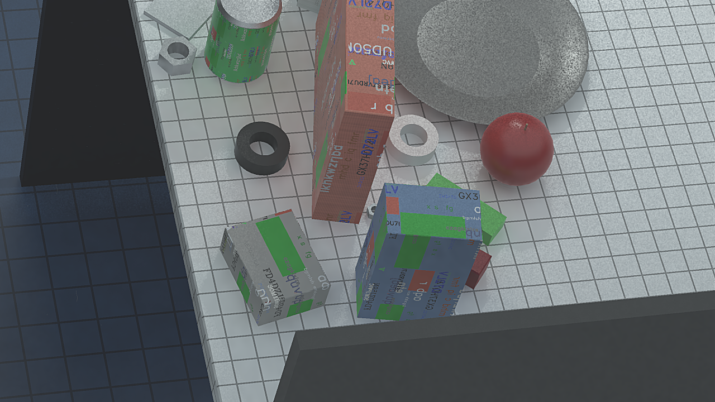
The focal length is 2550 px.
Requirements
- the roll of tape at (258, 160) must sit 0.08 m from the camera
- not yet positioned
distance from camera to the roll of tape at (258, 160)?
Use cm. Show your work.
Actual size: about 6.0 cm
Edge pixels: (235, 141), (287, 155)
Apparent size = sqrt((287 - 235)^2 + (155 - 141)^2) = 54 px
Depth = focal length * actual size / apparent size = 2550 * 6.0 / 54 = 283.3 cm
